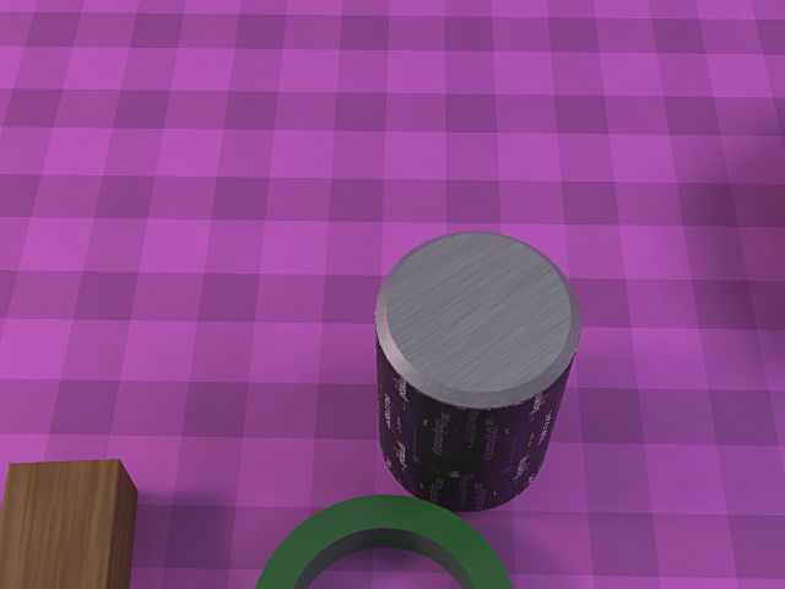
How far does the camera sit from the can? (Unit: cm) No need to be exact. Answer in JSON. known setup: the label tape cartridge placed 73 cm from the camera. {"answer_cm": 36}
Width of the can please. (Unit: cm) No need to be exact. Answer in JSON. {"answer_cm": 7}
